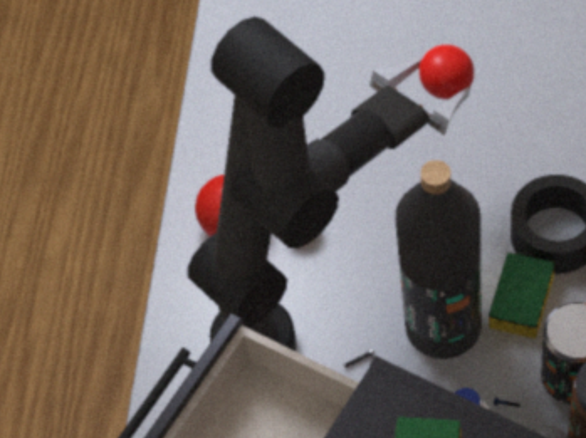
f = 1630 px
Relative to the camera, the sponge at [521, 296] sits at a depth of 1.9 m.
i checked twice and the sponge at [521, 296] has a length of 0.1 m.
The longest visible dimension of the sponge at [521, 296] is 0.1 m.
